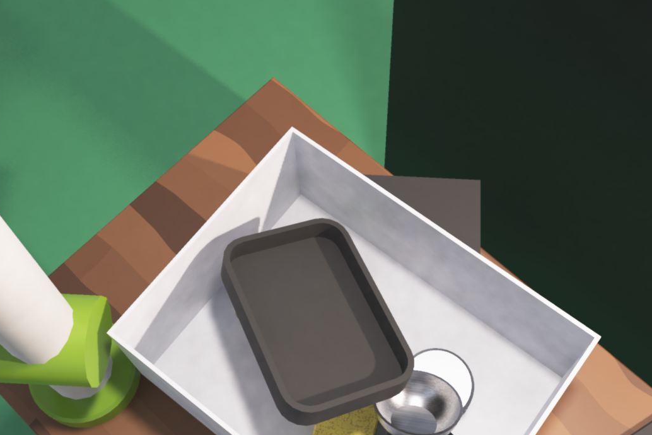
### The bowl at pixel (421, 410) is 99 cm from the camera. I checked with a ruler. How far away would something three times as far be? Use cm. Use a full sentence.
That comes to 297 centimeters.

